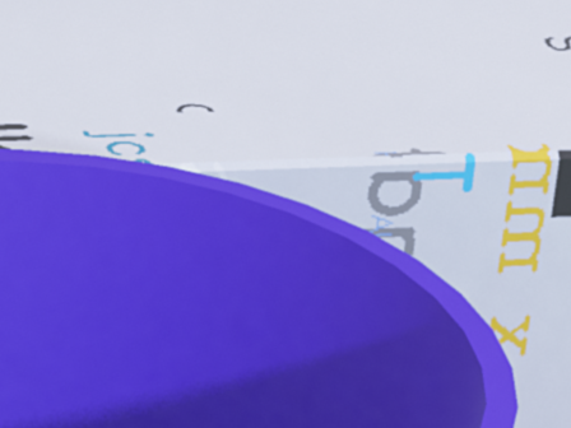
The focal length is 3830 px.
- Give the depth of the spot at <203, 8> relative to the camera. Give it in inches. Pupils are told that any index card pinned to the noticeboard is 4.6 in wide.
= 19
